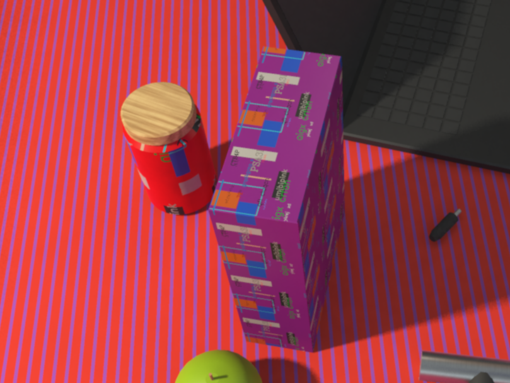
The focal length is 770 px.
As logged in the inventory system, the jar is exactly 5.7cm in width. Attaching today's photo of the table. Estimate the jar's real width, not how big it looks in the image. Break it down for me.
Real size ≈ 5.7 cm (as stated)
Answer: 5.7 cm
